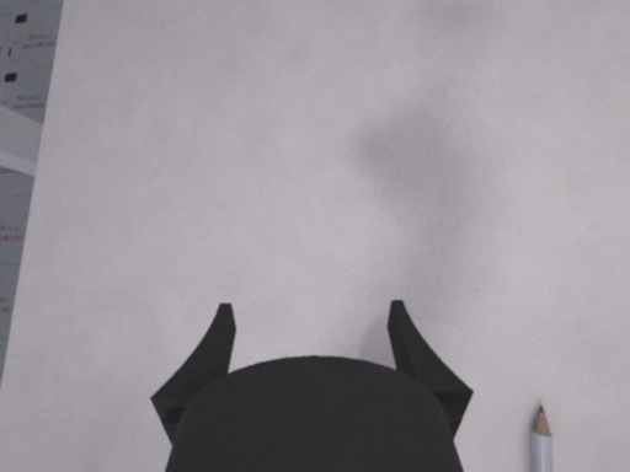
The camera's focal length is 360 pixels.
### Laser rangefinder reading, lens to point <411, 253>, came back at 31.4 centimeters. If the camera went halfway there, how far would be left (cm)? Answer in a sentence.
That would be 15.7 centimeters.

